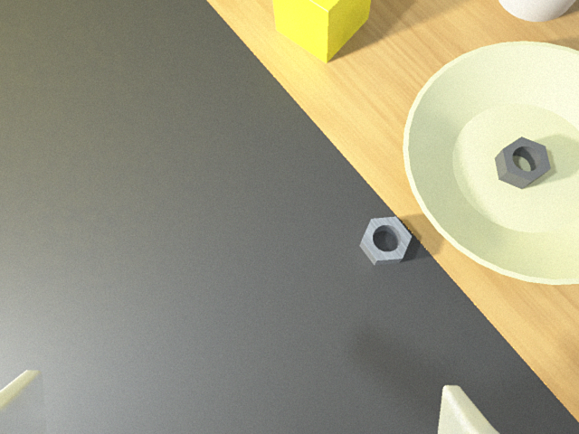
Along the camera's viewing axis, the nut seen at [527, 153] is 28.3cm out.
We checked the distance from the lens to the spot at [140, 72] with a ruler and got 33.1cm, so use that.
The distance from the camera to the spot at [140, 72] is 33.1cm.
